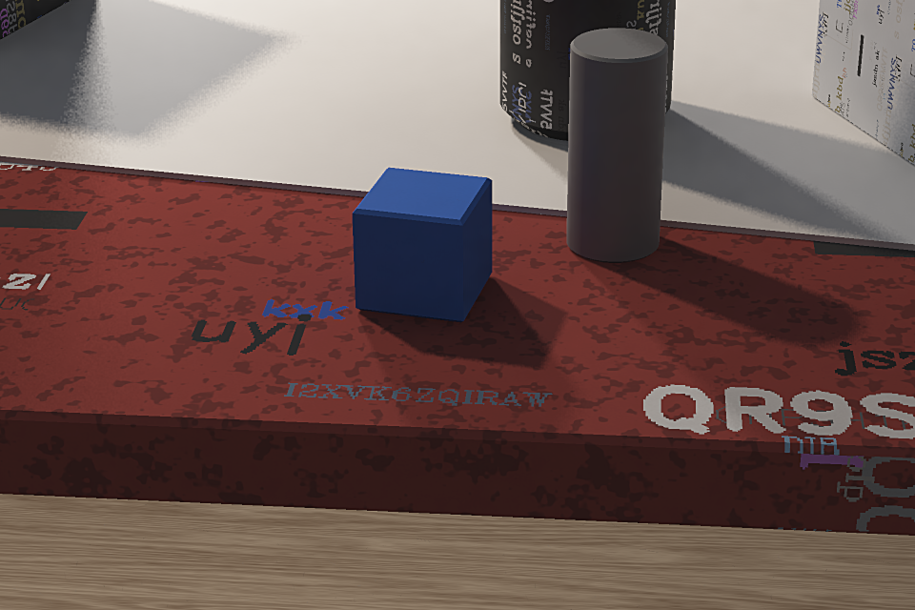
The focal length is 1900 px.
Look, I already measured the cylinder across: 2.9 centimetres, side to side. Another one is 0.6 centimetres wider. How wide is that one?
It works out to 3.5 centimetres.

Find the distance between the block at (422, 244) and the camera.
Depth: 55.2 centimetres.

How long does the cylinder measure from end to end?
It's 7.3 centimetres long.

